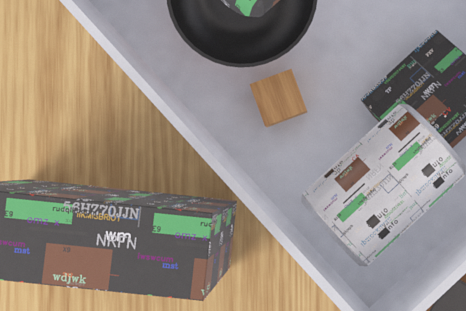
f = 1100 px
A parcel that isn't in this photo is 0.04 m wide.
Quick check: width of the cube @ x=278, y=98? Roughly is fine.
Approximately 0.04 m.
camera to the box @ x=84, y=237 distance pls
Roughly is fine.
The camera is 0.72 m from the box @ x=84, y=237.
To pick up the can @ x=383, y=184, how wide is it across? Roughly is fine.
About 0.07 m.
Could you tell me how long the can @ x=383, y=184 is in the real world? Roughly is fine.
Looks like 0.11 m.
